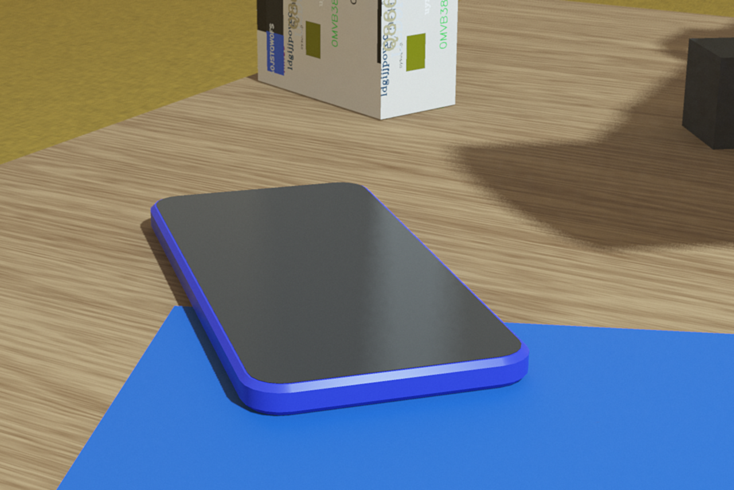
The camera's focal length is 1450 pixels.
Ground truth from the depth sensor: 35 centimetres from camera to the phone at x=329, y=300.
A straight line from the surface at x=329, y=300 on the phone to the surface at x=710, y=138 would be 21 centimetres long.
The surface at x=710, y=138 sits 50.8 centimetres from the camera.
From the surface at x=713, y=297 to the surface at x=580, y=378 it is 6.7 centimetres.
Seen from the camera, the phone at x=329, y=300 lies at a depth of 35 centimetres.
